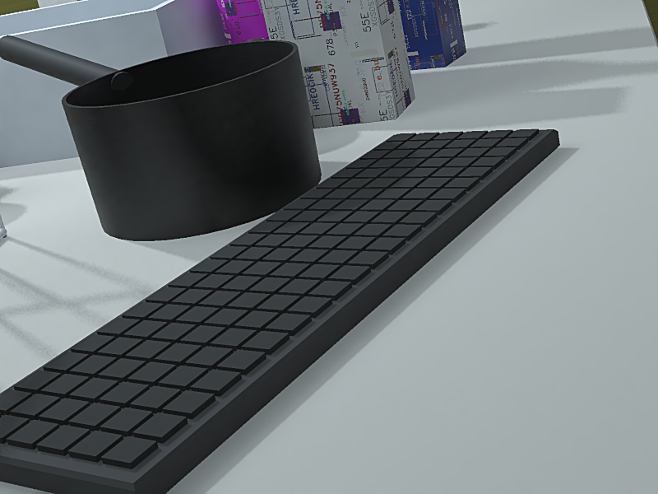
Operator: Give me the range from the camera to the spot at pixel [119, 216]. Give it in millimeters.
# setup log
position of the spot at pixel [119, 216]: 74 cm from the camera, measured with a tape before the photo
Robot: 740 mm
